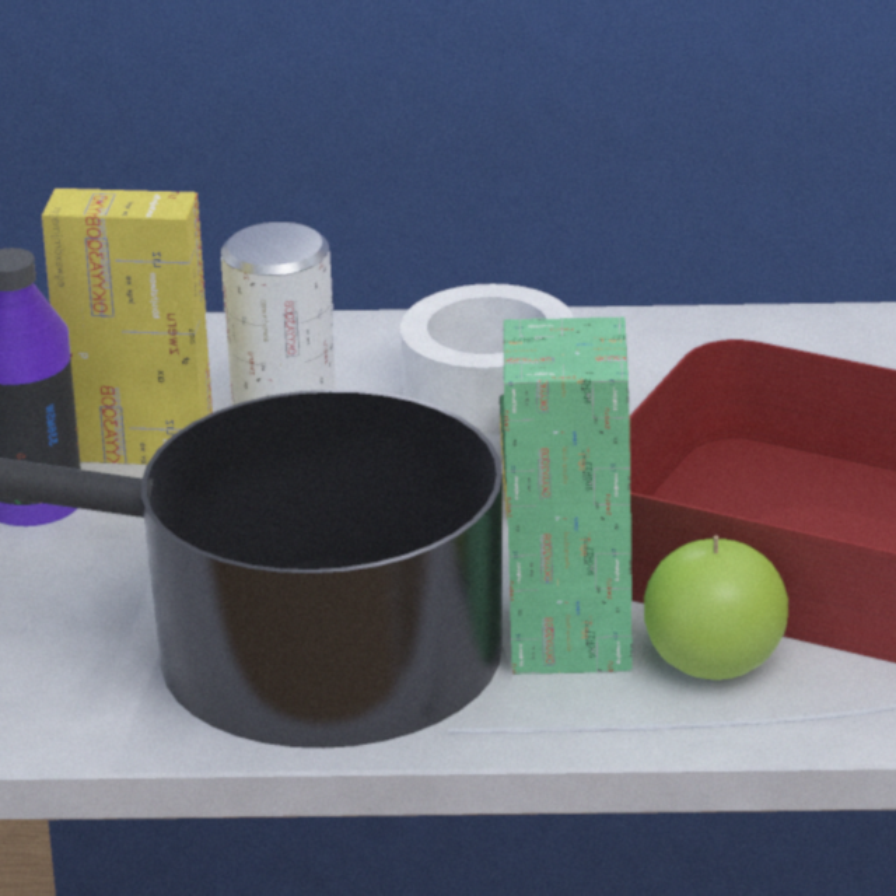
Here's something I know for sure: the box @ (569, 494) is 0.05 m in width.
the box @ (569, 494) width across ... 0.05 m
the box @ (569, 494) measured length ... 0.15 m
